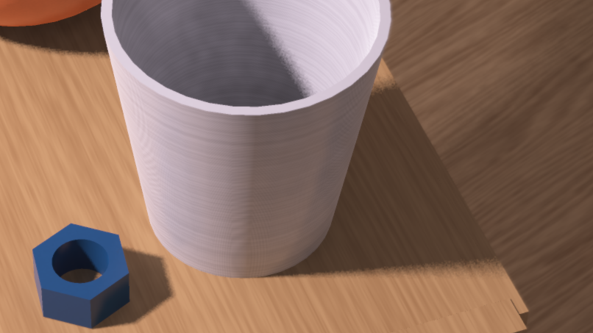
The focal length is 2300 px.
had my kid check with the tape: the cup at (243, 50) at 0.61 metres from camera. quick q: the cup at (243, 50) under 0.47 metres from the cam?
no

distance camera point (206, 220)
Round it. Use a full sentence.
Seen from the camera, point (206, 220) lies at a depth of 0.58 metres.

